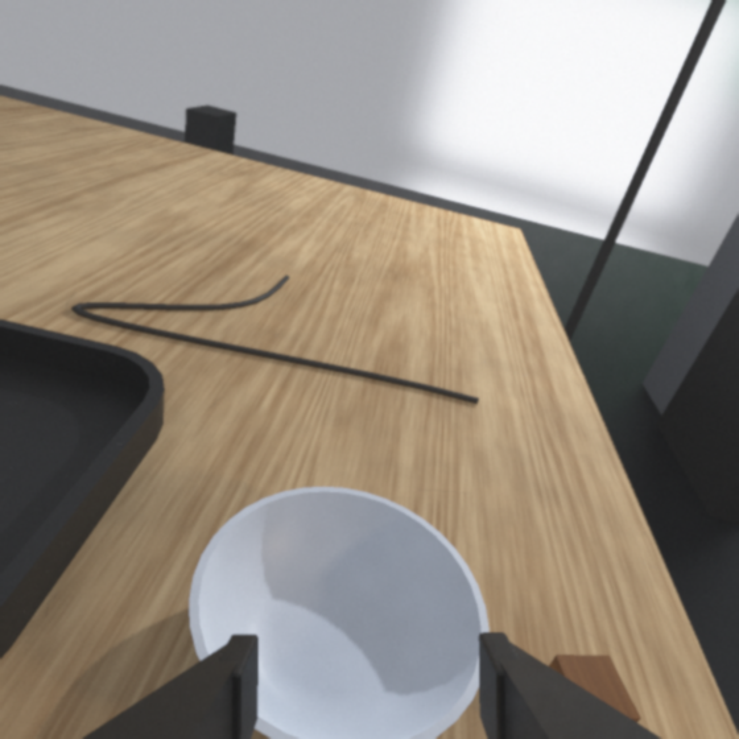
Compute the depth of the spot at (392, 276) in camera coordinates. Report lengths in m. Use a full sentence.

The distance between the lens and the spot at (392, 276) is 0.567 meters.

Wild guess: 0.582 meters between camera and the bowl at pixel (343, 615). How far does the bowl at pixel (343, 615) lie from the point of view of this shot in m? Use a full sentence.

Measured from the camera, the bowl at pixel (343, 615) is 0.216 meters away.

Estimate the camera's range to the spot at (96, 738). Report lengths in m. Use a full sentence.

The distance from the camera to the spot at (96, 738) is 0.081 meters.

